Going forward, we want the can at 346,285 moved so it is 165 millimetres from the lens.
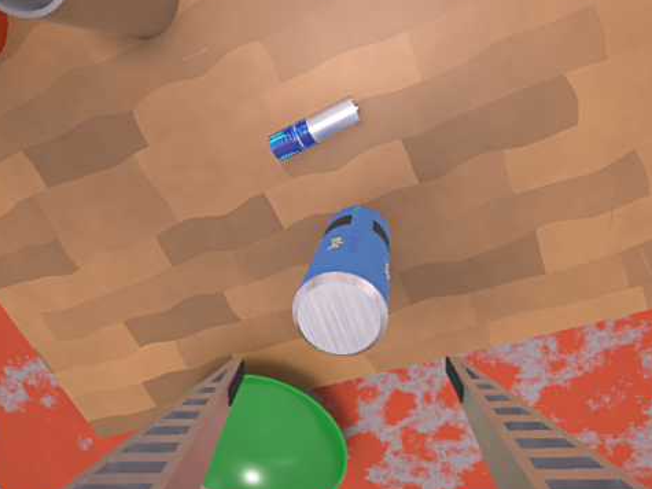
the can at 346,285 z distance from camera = 205 millimetres
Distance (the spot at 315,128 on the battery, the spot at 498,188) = 149 millimetres
